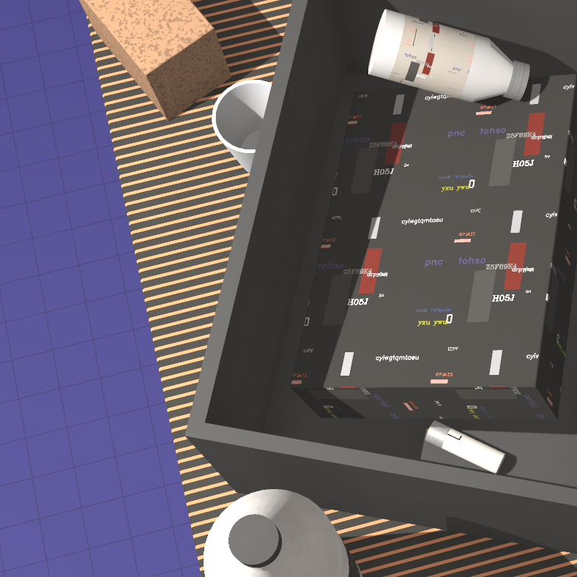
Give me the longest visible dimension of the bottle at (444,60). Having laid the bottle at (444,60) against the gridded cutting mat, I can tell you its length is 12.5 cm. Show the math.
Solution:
Actual size = 12.5 cm (from the question)
So the length is 12.5 cm.
